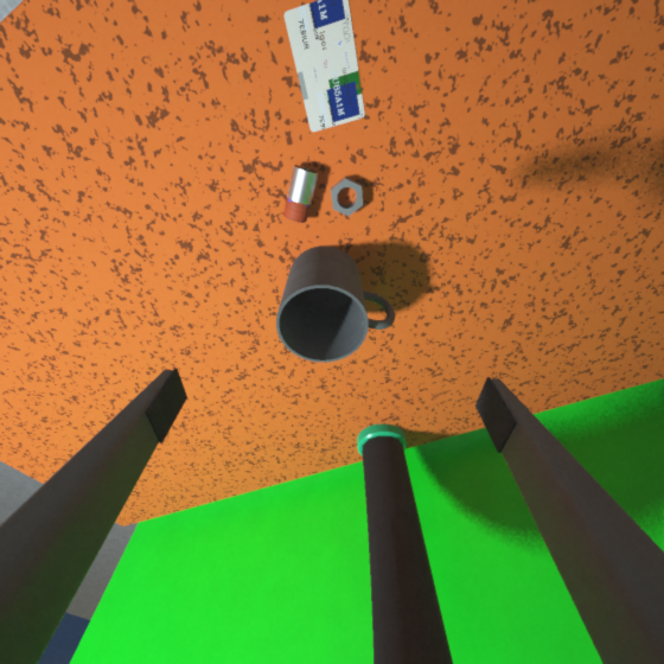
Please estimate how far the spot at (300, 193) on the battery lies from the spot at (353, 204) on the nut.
about 58 mm
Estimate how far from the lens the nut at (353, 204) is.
about 325 mm
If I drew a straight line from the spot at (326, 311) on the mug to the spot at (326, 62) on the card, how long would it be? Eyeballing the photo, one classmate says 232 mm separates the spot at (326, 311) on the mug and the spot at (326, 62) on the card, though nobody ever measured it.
about 254 mm
